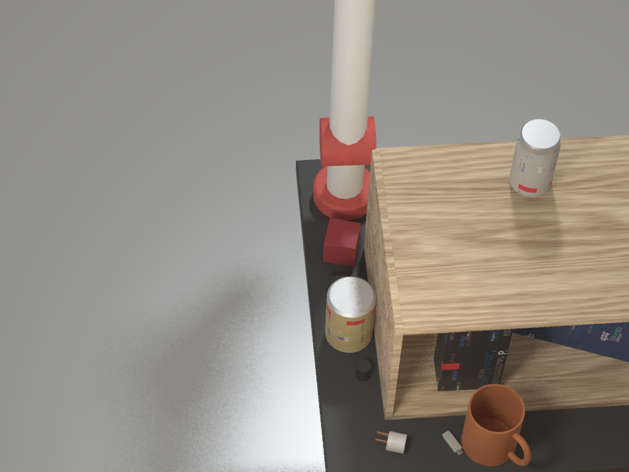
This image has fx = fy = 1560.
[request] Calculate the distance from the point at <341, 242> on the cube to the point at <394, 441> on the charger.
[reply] About 0.35 meters.
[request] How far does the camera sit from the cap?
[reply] About 2.37 meters.
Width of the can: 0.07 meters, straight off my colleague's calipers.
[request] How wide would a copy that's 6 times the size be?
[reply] 0.42 meters.
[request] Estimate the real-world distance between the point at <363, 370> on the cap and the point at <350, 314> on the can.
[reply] About 0.09 meters.
